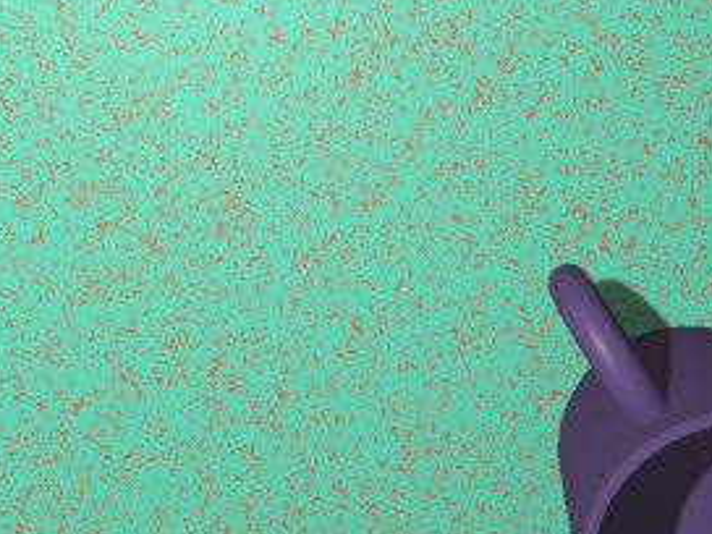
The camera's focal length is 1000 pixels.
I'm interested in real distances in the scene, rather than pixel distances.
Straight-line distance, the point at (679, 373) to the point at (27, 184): 187 millimetres.
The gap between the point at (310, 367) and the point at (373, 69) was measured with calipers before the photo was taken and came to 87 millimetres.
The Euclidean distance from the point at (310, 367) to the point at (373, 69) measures 87 millimetres.
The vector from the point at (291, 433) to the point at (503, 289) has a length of 77 millimetres.
